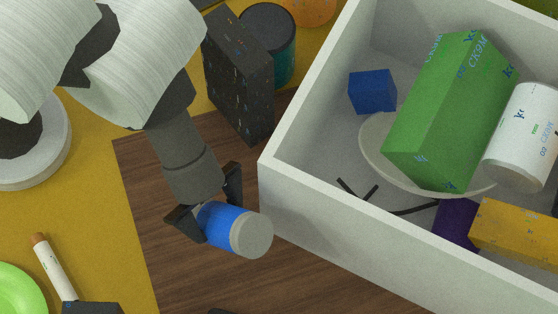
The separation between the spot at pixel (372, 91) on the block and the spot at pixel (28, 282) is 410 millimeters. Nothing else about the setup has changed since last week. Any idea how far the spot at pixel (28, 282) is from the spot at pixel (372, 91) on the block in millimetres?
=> 410 millimeters
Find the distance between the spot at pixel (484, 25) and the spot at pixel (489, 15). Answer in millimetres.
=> Roughly 22 millimeters
